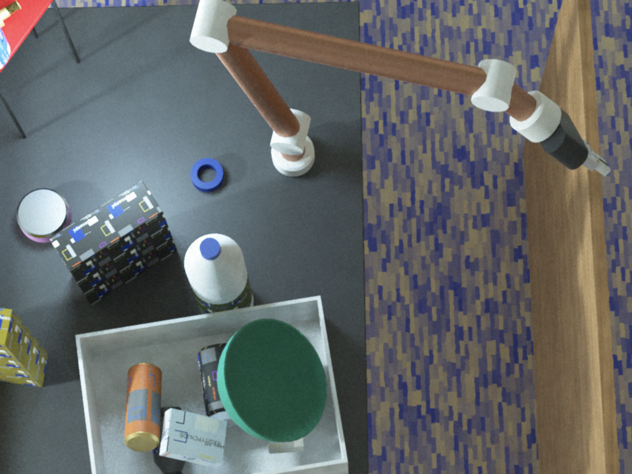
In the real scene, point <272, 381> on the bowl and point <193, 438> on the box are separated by 0.5ft, point to point.
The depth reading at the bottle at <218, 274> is 8.1ft.
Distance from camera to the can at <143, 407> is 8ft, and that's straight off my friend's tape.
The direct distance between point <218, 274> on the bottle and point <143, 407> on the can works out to 0.8ft.
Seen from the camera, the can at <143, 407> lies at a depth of 8ft.
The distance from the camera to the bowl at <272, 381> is 8.1ft.
